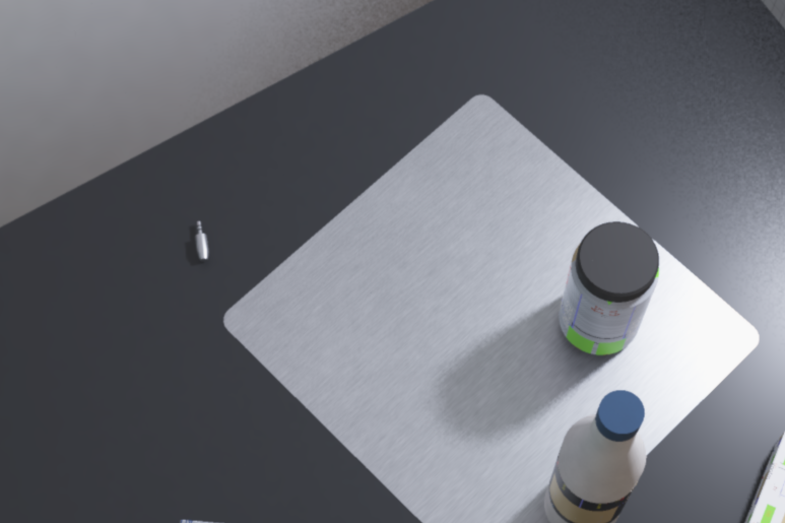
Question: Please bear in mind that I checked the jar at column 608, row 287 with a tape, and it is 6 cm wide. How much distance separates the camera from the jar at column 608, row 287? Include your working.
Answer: Real size = 6.0 cm, as given
Endpoints: (568, 278), (650, 298)
Apparent size = √((650 − 568)² + (298 − 278)²) = 84 px
Focal length ≈ 1410 px
Depth = focal length × real size ÷ apparent size = 1410 × 6.0 ÷ 84 = 100.7 cm
